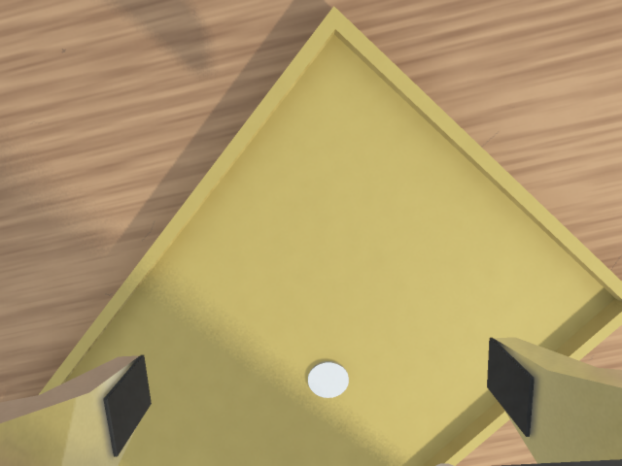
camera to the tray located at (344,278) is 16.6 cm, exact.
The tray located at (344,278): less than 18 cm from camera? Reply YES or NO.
YES

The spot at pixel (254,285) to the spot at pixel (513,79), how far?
It comes to 13.8 cm.

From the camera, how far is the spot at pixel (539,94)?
The camera is 14.8 cm from the spot at pixel (539,94).

